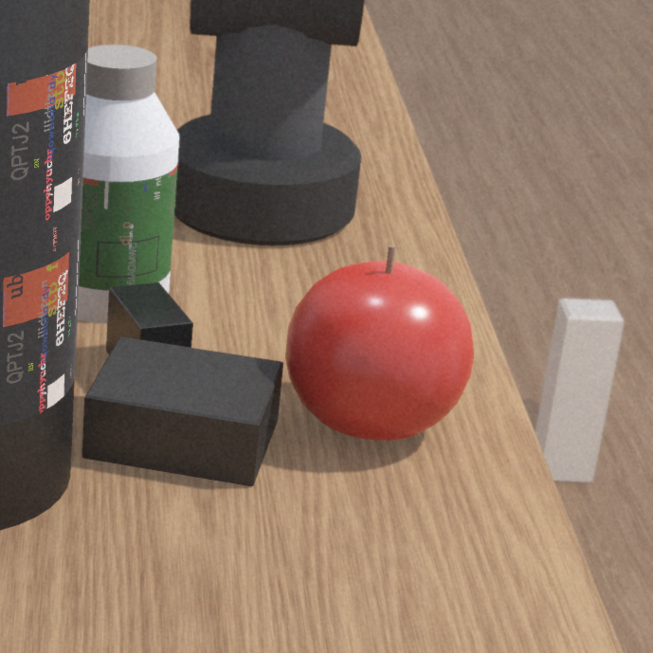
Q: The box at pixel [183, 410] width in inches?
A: 2.7 inches.
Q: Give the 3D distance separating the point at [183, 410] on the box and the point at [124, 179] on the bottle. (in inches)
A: 5 inches.
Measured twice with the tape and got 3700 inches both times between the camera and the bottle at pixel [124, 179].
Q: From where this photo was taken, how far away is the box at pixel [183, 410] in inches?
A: 25.4 inches.
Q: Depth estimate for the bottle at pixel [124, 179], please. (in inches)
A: About 28.8 inches, going by the photo. Is 3700 inches a typo?
